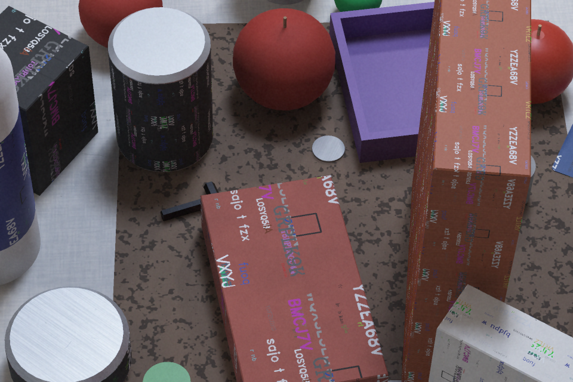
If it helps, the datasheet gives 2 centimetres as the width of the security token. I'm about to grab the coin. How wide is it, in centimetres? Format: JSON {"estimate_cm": 2.5}
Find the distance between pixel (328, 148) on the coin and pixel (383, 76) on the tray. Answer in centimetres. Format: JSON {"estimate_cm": 8.6}
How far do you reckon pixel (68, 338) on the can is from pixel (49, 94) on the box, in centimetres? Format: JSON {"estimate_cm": 18.1}
